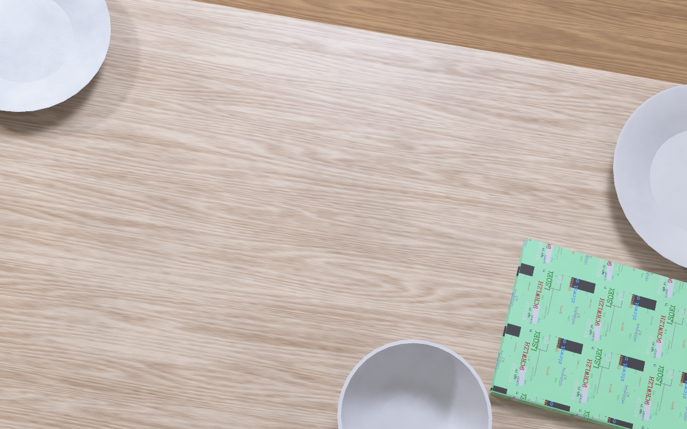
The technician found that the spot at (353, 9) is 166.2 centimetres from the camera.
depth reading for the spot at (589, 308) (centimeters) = 100.6
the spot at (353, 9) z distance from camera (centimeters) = 166.2
